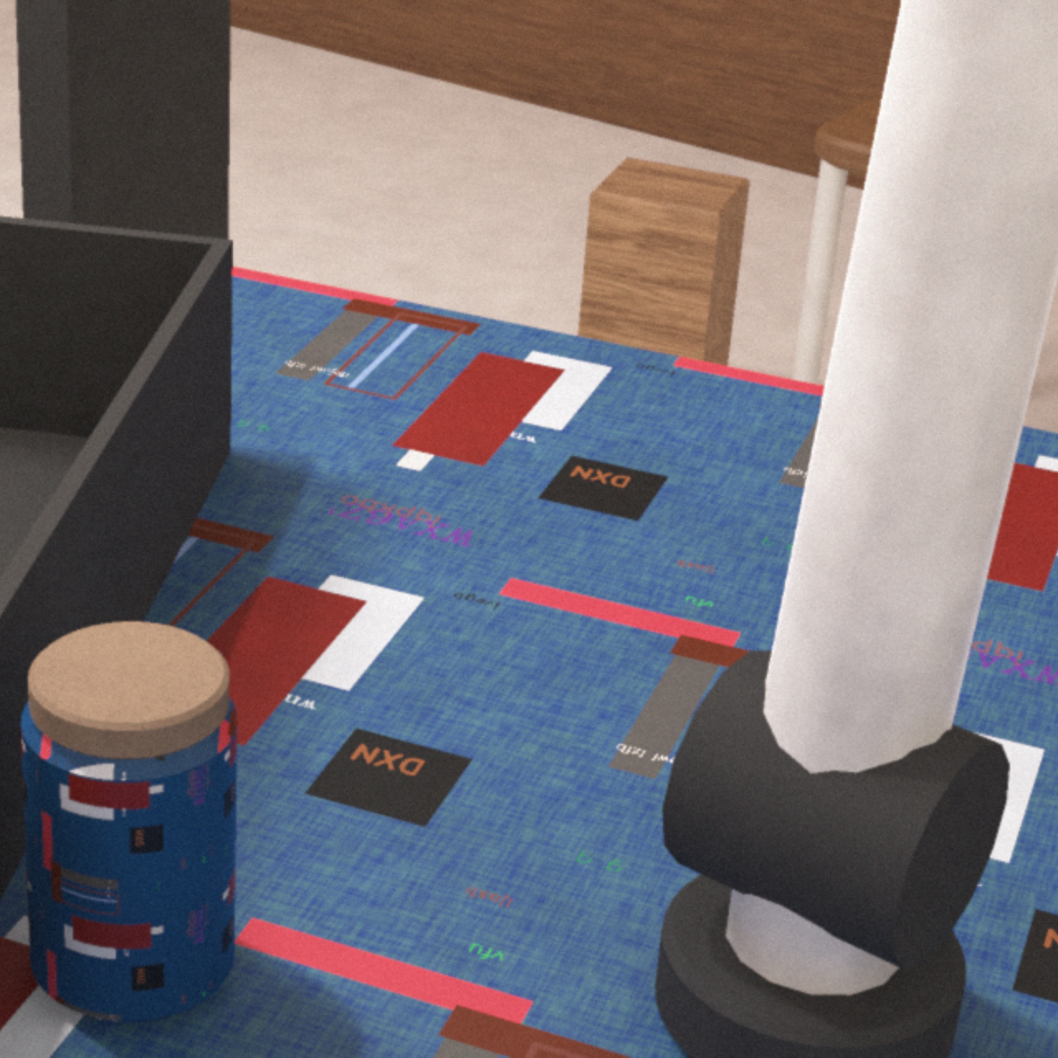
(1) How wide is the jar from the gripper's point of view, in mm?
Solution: 73
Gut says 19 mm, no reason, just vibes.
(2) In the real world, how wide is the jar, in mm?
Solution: 73
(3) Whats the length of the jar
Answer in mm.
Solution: 143
